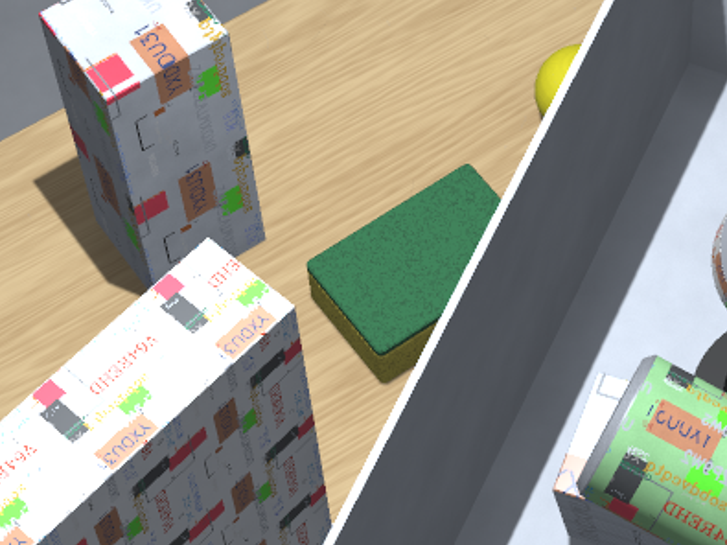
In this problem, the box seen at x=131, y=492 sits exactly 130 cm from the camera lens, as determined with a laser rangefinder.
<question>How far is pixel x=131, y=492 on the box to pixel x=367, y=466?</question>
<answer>~14.8 cm</answer>
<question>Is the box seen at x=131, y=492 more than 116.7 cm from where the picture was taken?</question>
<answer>Yes</answer>
